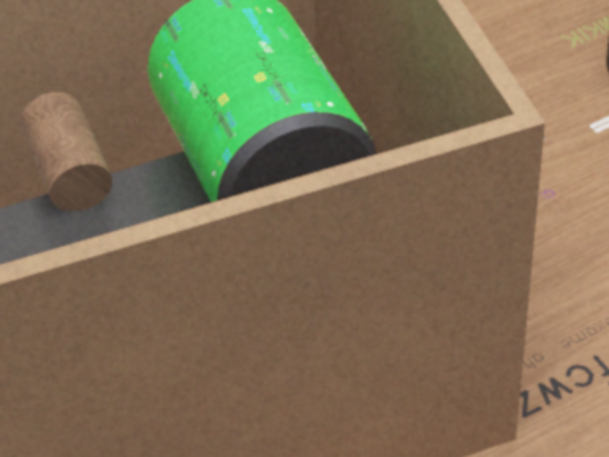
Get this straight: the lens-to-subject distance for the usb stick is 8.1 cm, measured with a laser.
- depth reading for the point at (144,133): 101 cm
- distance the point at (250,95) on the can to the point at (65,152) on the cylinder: 9.1 cm
